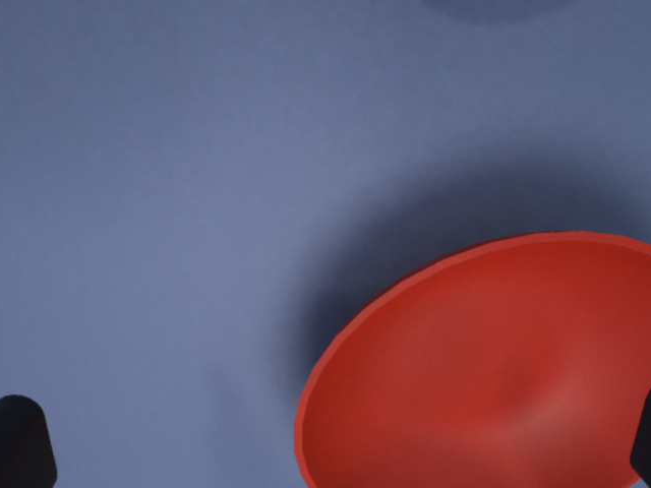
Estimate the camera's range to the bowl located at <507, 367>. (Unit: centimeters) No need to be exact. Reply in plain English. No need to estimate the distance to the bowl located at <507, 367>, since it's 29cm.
Relative to the camera, the bowl located at <507, 367> sits at a depth of 29cm.

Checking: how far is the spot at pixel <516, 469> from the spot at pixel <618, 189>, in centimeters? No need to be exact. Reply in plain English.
The distance from the spot at pixel <516, 469> to the spot at pixel <618, 189> is 18cm.

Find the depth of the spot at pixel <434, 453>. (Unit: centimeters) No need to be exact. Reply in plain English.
In camera coordinates, the spot at pixel <434, 453> has a depth of 31cm.

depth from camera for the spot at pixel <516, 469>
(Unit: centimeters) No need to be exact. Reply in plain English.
The spot at pixel <516, 469> has a depth from the camera of 31cm.

